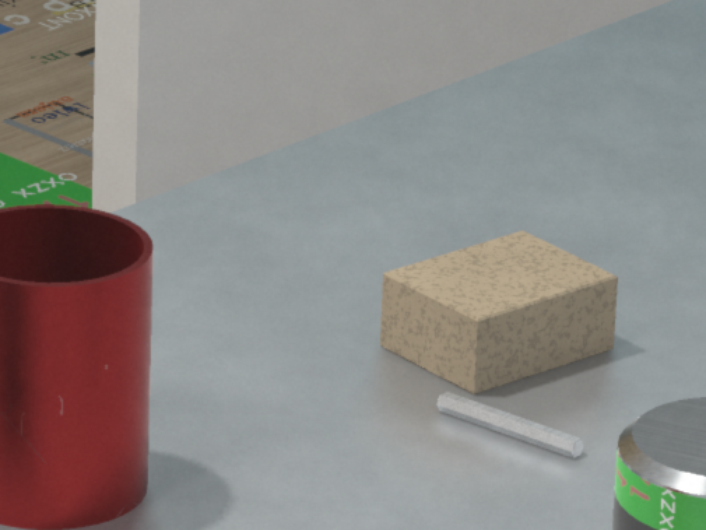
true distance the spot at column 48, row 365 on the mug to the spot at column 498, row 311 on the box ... 0.2 metres
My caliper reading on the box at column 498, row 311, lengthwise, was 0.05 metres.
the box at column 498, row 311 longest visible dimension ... 0.05 metres
